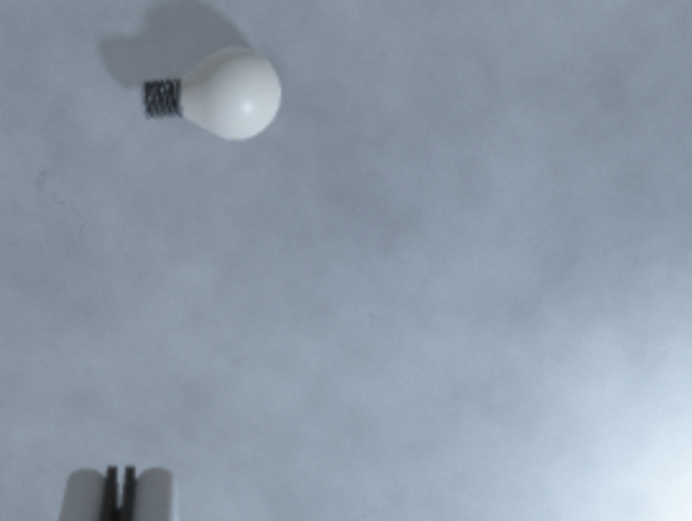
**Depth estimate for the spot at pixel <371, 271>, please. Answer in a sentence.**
Measured from the camera, the spot at pixel <371, 271> is 40.1 cm away.

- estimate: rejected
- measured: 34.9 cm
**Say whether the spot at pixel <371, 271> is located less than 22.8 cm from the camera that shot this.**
No.

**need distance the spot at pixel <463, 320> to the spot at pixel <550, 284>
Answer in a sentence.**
Going straight from the spot at pixel <463, 320> to the spot at pixel <550, 284> covers 2.9 cm.

